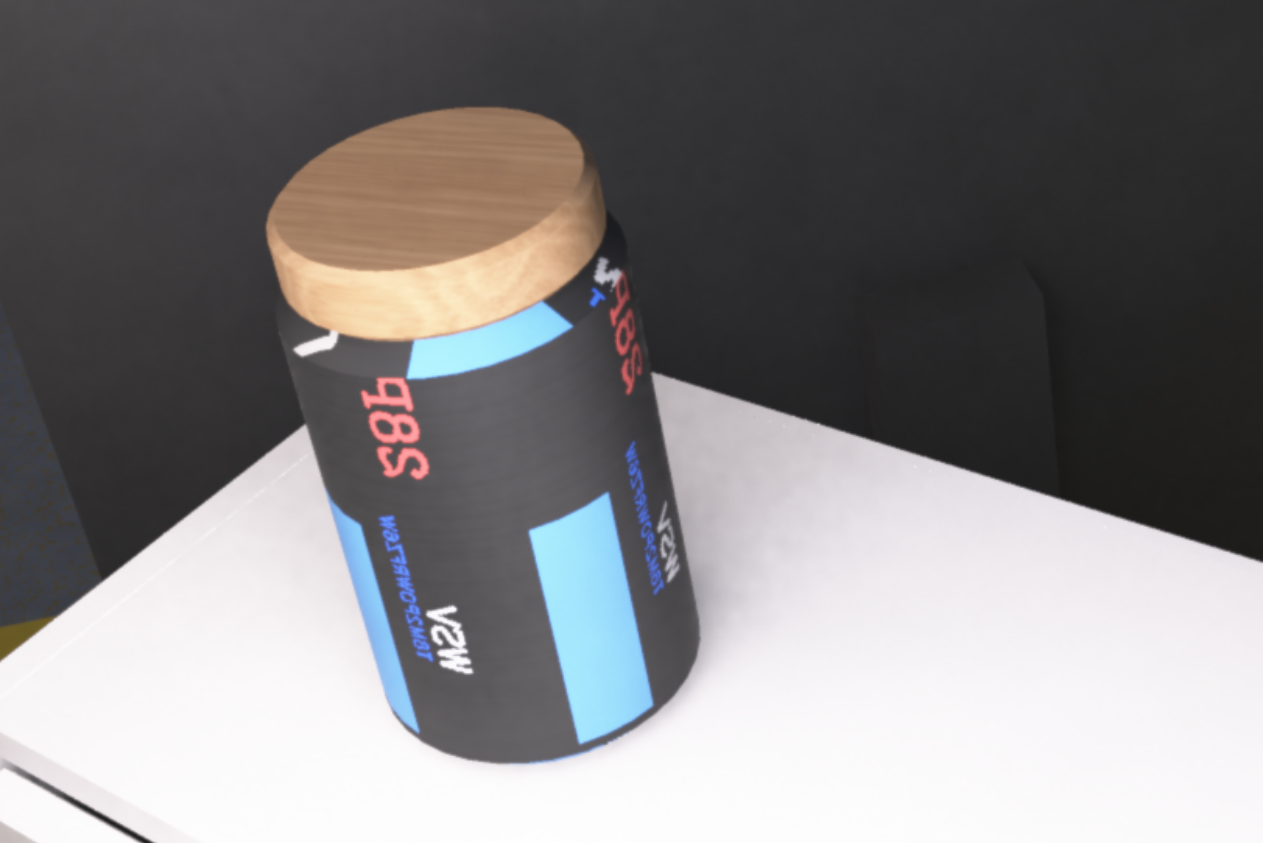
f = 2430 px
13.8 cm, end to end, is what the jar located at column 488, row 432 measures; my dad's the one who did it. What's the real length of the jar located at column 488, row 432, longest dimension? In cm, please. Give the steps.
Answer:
Actual size = 13.8 cm (from the question)
No estimate is needed, so the answer is 13.8 cm.
